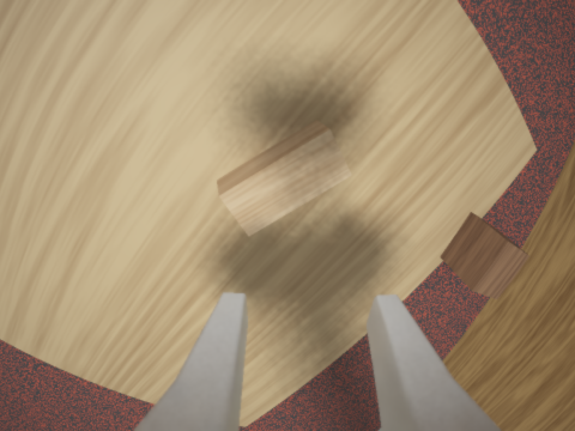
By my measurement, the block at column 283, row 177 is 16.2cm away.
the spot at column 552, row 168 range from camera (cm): 23.9
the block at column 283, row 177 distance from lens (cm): 16.2
